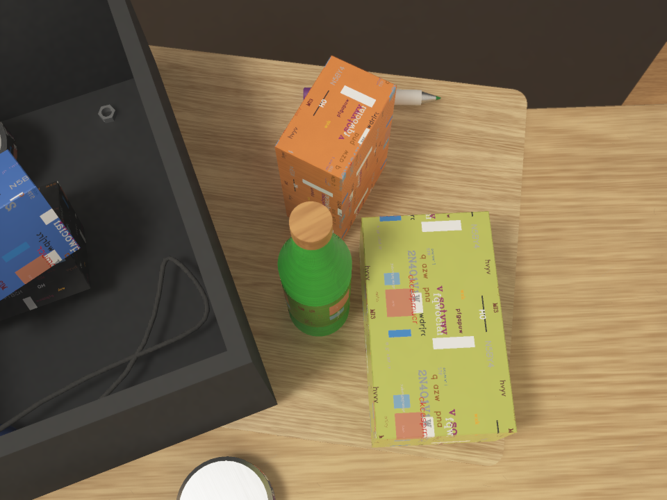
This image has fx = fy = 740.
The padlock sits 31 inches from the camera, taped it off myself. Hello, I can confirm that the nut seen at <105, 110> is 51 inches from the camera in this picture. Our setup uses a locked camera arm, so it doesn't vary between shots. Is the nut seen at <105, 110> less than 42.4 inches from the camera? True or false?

false

